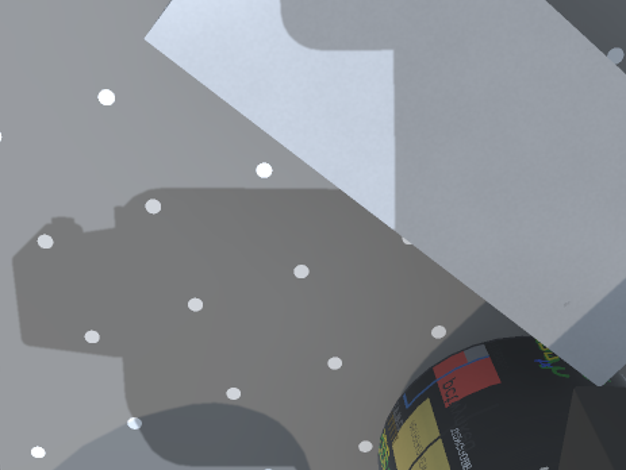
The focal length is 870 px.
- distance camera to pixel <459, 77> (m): 0.15
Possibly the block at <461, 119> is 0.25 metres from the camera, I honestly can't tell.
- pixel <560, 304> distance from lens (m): 0.17
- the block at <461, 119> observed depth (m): 0.15
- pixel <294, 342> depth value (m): 0.21
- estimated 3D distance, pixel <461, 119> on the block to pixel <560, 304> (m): 0.04
